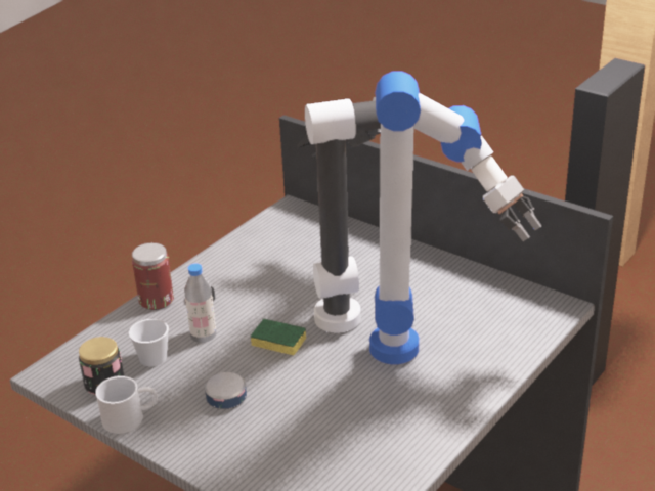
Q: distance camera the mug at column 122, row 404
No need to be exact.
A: roughly 210 centimetres
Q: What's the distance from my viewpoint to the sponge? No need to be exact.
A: roughly 234 centimetres
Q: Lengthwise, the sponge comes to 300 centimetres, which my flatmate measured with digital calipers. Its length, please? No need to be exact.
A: 300 centimetres can't be right. It looks like about 11 centimetres.
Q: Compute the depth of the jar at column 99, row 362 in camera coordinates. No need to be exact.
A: roughly 219 centimetres
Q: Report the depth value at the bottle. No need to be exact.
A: roughly 232 centimetres
